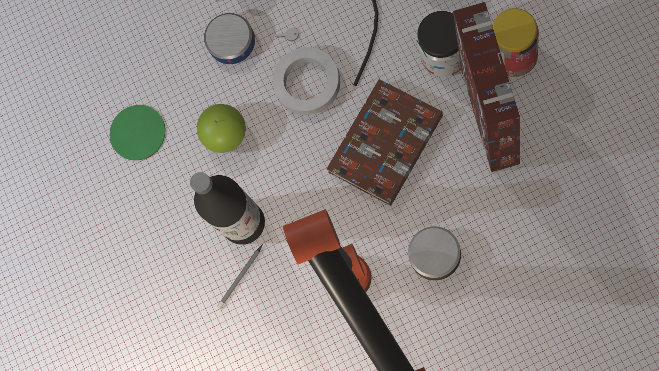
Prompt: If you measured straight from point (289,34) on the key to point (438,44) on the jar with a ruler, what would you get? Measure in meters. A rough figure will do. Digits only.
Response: 0.3

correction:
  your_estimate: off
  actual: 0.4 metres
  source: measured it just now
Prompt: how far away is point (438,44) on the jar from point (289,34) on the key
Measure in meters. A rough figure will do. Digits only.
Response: 0.4

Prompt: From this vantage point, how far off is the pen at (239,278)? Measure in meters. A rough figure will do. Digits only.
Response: 2.9

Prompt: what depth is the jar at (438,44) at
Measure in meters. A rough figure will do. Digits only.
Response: 2.8

